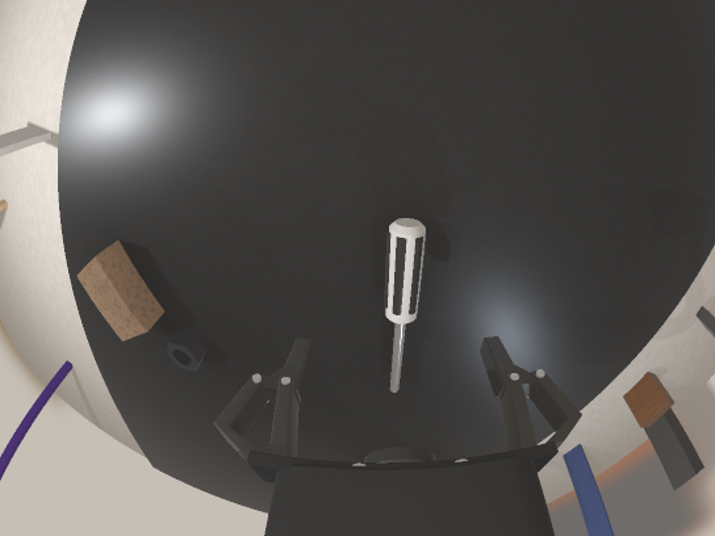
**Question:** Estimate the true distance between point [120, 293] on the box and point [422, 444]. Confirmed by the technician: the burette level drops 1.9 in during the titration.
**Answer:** A string stretched from point [120, 293] on the box to point [422, 444] would measure 13.2 in.

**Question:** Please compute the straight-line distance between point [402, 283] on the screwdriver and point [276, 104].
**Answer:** Between point [402, 283] on the screwdriver and point [276, 104], the distance is 4.7 in.

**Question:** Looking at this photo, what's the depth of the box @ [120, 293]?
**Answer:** The box @ [120, 293] is at a depth of 6.9 in.

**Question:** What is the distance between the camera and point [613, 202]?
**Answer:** Relative to the camera, point [613, 202] sits at a depth of 5.5 in.

